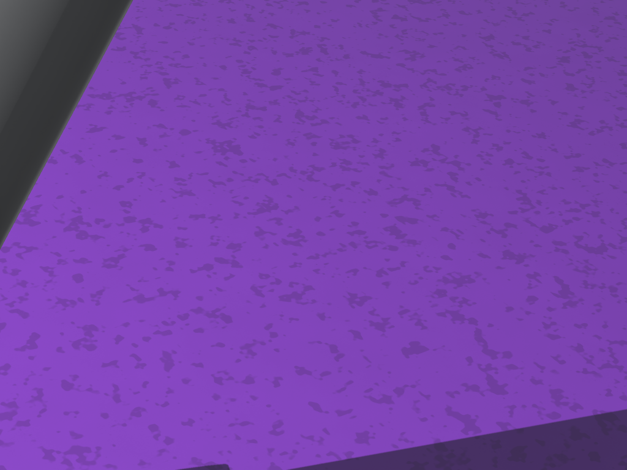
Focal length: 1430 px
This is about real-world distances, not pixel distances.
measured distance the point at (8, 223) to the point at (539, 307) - 15.3 inches.
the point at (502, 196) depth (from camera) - 35.4 inches.
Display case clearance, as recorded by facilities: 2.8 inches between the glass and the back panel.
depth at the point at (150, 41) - 41.2 inches.
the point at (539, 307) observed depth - 31.3 inches.
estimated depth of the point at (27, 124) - 18.1 inches.
